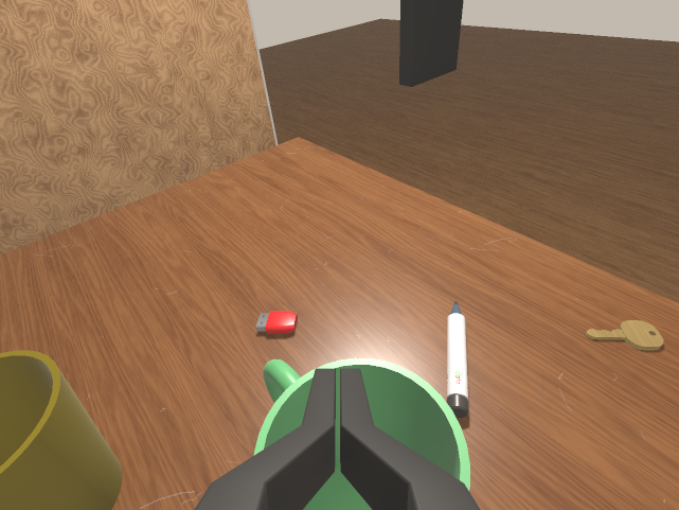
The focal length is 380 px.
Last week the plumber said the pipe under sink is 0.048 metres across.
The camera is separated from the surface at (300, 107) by 2.772 metres.
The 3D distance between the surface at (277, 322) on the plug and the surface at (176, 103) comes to 0.408 metres.
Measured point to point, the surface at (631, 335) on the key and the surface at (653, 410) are 0.052 metres apart.
